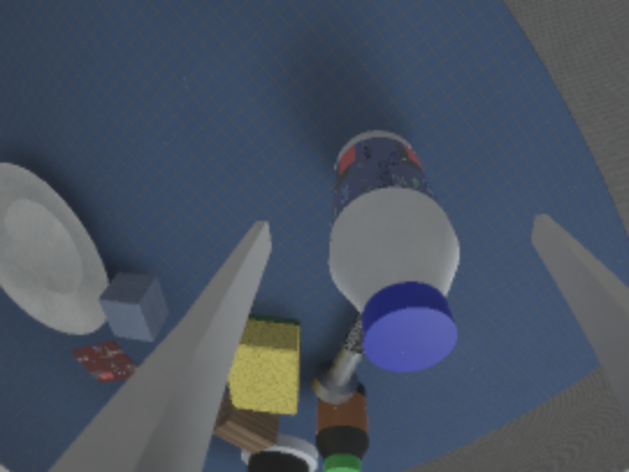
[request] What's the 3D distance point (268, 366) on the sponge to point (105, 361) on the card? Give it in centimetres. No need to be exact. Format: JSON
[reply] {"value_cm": 22}
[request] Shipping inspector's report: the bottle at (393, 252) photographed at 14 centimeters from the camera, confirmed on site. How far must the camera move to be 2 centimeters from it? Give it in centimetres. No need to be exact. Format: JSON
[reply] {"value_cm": 12}
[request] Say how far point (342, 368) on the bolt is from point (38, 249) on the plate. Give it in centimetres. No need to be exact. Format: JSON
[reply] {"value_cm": 31}
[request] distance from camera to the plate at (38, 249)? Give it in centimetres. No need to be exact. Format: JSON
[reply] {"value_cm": 33}
